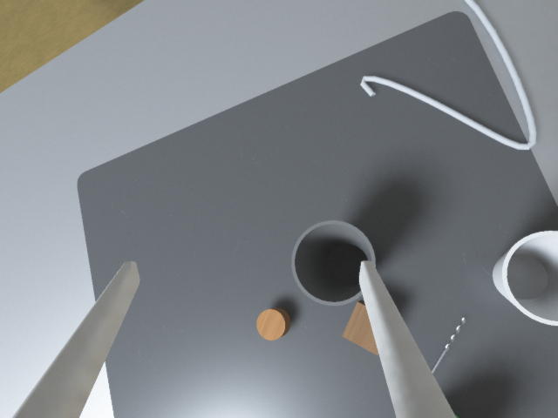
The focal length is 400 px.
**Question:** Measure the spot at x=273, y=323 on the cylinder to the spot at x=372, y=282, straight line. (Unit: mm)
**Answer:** 295 mm.

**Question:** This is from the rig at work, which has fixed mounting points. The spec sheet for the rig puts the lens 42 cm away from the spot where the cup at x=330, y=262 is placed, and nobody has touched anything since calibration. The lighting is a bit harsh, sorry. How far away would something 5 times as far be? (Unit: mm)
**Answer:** 2100 mm.

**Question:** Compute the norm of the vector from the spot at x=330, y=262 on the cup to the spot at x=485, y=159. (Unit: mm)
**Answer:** 184 mm.

